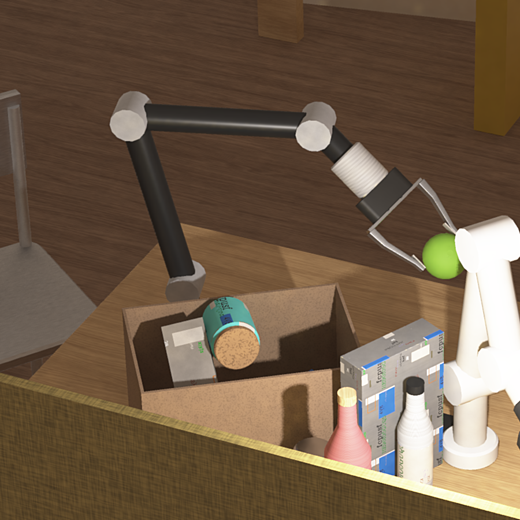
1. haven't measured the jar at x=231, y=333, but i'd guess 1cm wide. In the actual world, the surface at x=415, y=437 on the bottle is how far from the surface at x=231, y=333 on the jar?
~36cm
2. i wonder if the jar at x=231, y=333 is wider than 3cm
yes
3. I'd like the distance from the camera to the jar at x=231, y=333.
I'd estimate 440cm.
